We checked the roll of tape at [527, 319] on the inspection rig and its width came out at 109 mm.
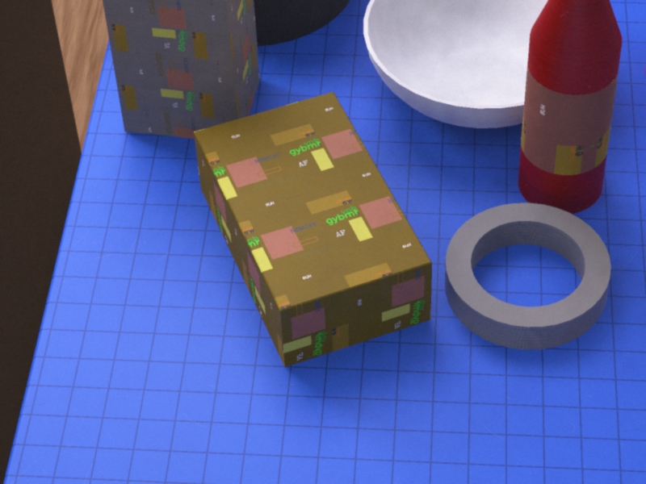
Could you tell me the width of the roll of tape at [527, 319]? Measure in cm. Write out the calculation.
Actual size = 10.9 cm, as given
Answer: 10.9 cm
